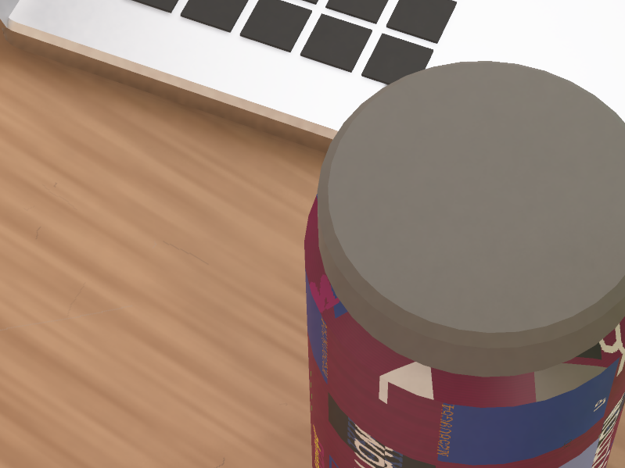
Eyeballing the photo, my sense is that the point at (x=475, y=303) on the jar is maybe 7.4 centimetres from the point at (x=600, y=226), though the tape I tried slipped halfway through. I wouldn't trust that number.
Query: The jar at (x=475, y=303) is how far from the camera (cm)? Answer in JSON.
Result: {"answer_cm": 32.6}
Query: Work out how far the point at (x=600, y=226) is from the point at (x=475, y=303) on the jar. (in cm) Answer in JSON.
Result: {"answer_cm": 2.8}
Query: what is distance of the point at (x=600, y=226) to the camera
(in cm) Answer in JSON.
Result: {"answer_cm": 33.4}
